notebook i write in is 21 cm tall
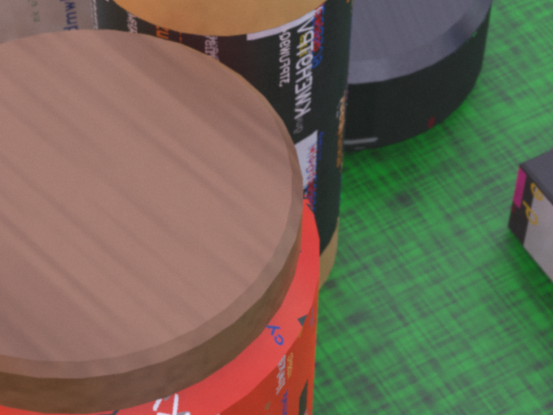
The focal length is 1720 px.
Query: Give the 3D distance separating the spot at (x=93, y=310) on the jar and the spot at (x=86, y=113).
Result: 4.4 cm
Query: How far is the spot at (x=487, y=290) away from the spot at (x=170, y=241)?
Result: 16.8 cm
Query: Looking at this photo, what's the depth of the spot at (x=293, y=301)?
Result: 30.9 cm
